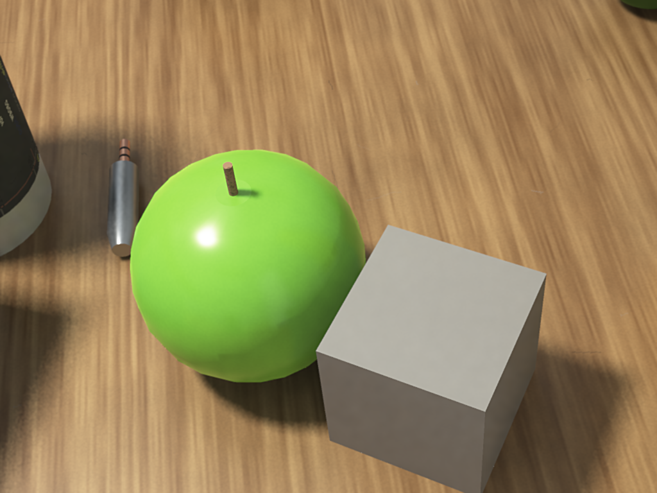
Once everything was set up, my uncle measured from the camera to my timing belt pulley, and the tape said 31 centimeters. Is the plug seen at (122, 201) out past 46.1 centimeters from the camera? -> nope
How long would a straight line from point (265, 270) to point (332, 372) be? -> about 3 centimeters
